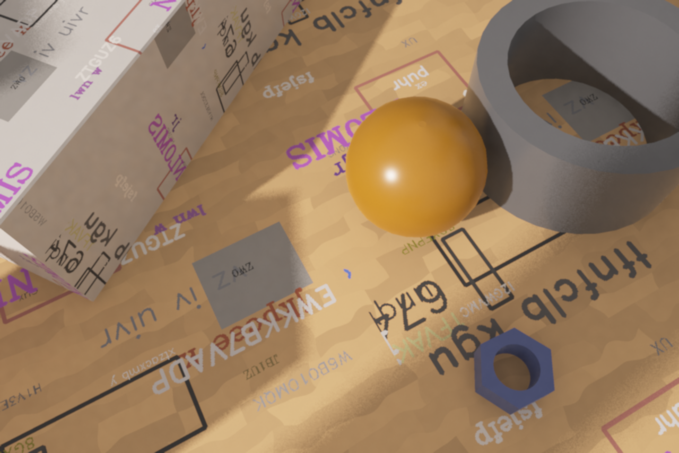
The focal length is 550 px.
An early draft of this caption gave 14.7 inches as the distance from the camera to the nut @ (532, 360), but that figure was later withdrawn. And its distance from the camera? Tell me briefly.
Roughly 8.1 inches.

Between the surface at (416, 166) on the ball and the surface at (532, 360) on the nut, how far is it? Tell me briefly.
That's roughly 3.4 inches.

